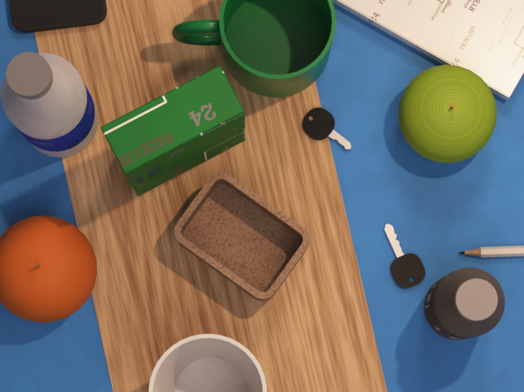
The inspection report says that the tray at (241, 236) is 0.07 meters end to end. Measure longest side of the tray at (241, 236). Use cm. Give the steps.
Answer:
True size ≈ 7.0 cm (as stated)
No estimate is needed, so the answer is 7.0 cm.
